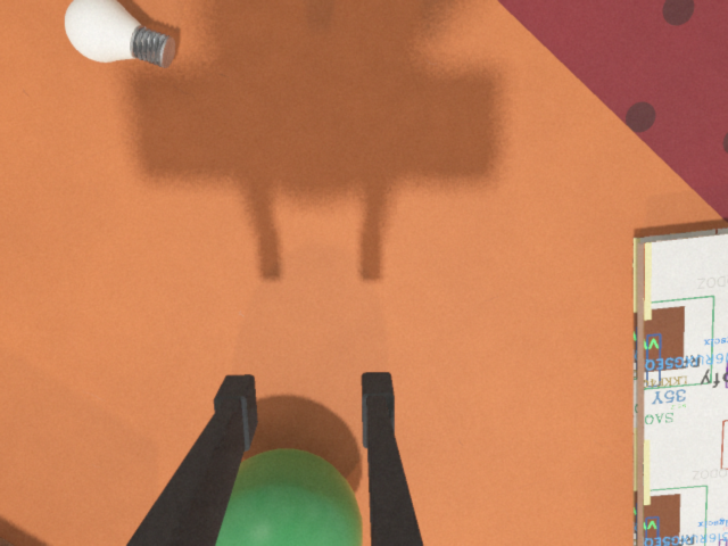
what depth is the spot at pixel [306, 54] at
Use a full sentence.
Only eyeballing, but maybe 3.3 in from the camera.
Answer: The camera depth at the spot at pixel [306, 54] is 8.4 in.
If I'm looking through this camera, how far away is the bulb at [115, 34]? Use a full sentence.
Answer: In camera coordinates, the bulb at [115, 34] has a depth of 7.6 in.
